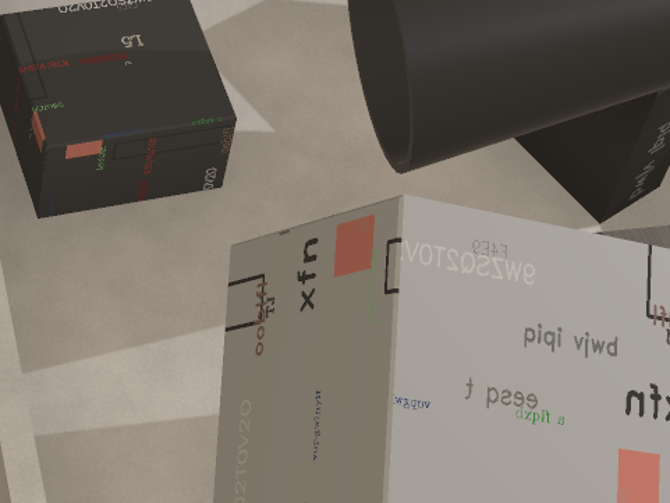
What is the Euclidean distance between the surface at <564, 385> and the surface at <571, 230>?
36 mm

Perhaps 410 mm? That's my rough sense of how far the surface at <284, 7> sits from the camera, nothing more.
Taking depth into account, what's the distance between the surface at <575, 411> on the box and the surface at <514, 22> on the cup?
184 mm

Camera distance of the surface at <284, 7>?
821 mm

